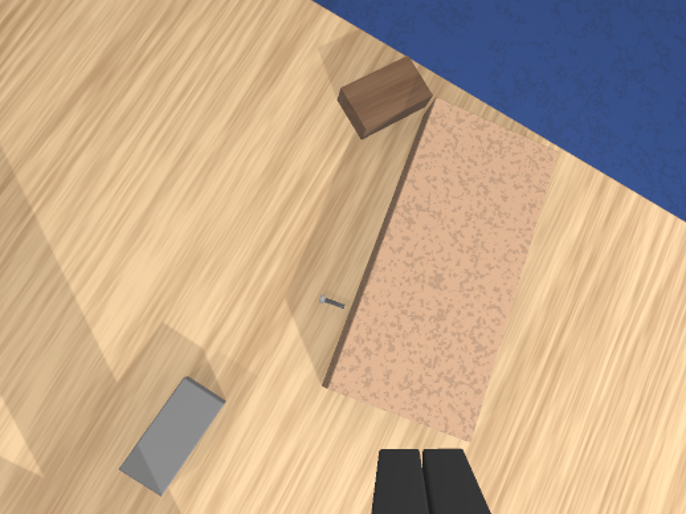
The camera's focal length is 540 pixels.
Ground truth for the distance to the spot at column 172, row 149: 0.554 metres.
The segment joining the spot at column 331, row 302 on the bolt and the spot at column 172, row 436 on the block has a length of 0.186 metres.
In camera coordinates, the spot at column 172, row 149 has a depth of 0.554 metres.
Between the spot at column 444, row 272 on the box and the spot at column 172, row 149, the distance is 0.298 metres.
